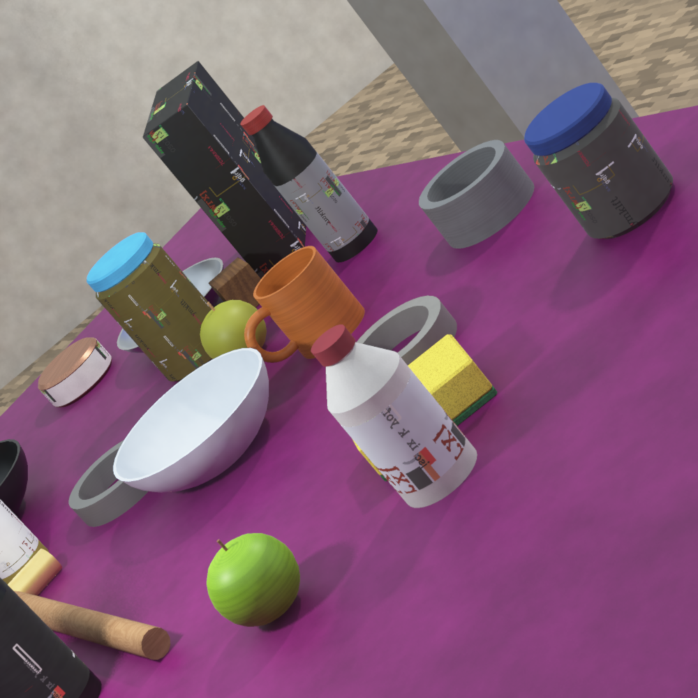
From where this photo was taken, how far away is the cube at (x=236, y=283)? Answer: 1.92m
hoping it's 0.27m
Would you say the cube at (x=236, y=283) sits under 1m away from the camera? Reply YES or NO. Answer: NO
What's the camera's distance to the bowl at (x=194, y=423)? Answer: 1.73m
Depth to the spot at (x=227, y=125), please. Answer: 1.99m
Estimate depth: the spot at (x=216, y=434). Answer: 1.59m
